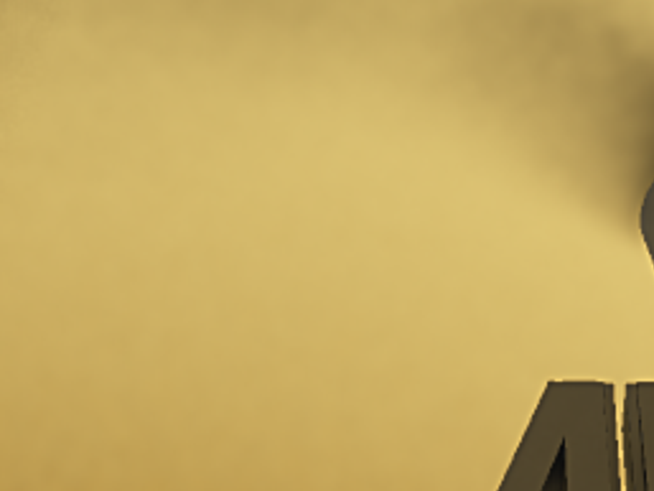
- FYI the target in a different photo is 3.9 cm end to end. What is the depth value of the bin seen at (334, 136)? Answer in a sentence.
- The bin seen at (334, 136) sits 13.9 cm from the camera.
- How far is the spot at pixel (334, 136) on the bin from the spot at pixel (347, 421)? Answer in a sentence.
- The vector from the spot at pixel (334, 136) on the bin to the spot at pixel (347, 421) has a length of 3.7 cm.
